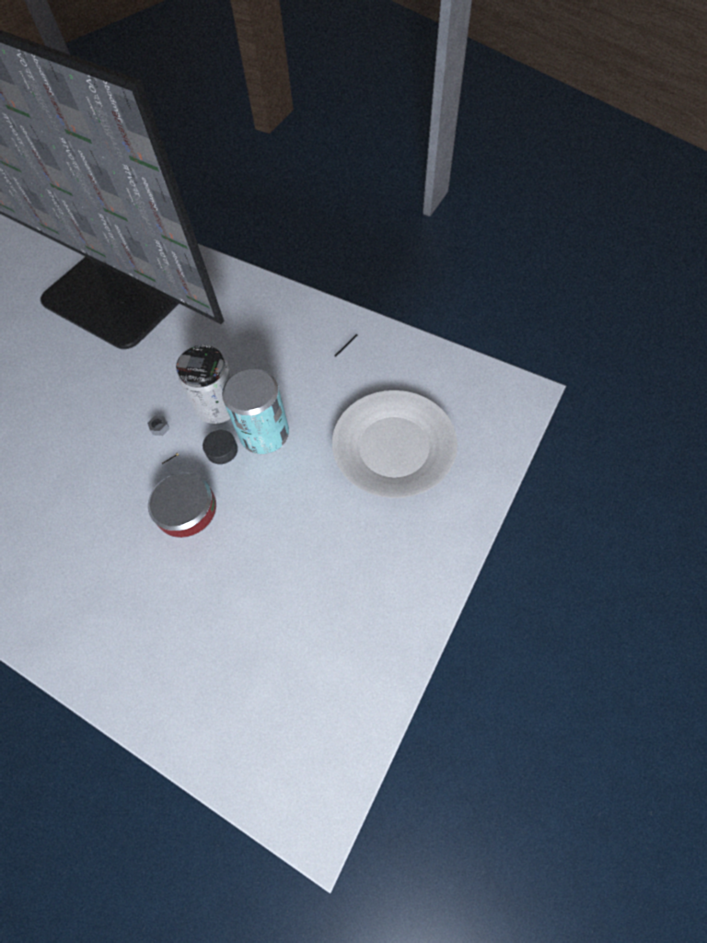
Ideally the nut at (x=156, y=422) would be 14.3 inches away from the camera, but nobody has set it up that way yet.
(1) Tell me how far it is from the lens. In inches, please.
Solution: 32.4
